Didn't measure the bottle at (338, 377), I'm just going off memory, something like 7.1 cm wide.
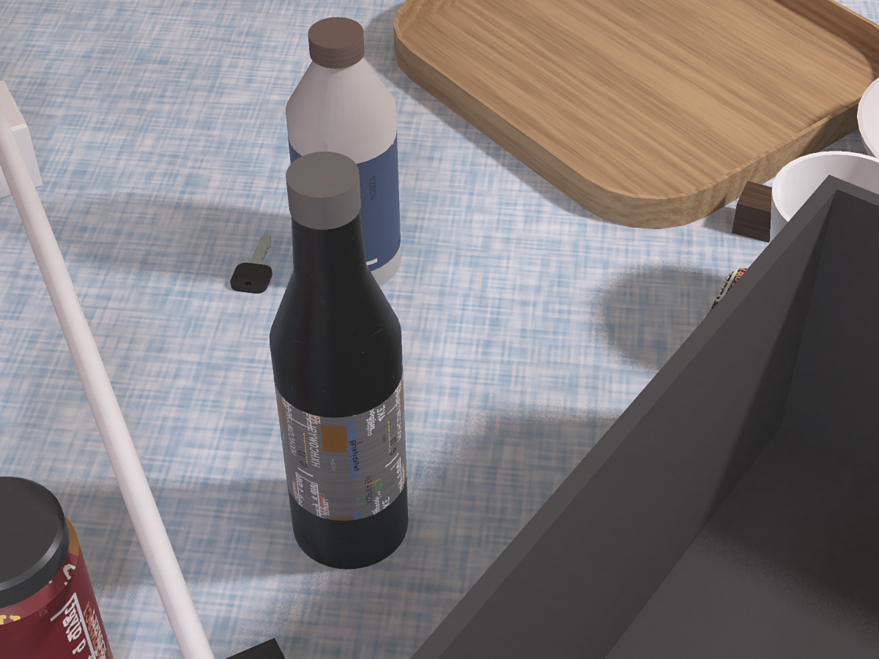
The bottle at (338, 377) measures 5.8 cm across.
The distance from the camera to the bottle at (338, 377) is 64.6 cm.
